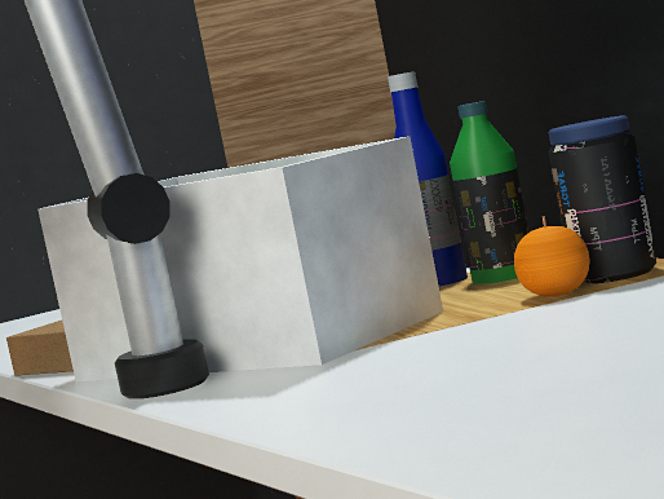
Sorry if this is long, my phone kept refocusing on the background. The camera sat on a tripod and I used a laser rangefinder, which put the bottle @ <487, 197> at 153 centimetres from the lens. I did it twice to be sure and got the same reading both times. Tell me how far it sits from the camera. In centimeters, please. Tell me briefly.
You said it's 153 centimetres.
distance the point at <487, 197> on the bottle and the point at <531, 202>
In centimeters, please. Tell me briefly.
64 centimetres
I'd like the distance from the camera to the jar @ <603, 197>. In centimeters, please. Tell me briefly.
138 centimetres from the camera.
